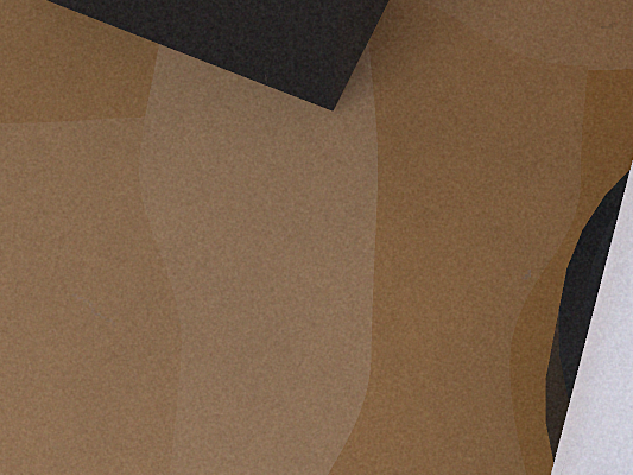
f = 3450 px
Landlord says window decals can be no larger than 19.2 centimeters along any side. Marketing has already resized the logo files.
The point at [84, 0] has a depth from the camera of 63.2 centimeters.
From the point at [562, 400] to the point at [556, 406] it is 0.7 centimeters.
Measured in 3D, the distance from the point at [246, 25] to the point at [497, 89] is 5 centimeters.
